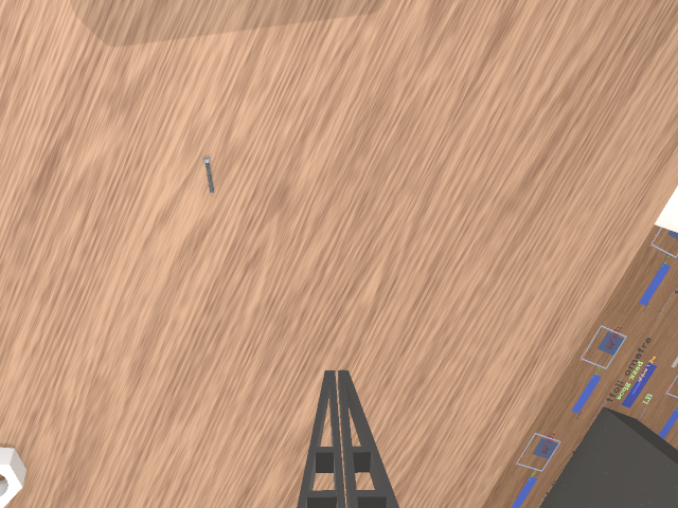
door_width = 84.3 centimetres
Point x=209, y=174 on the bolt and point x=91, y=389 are 15.9 centimetres apart.
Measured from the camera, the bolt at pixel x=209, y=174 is 35.2 centimetres away.
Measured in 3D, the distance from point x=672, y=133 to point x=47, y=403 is 46.3 centimetres.
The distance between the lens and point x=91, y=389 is 37.6 centimetres.
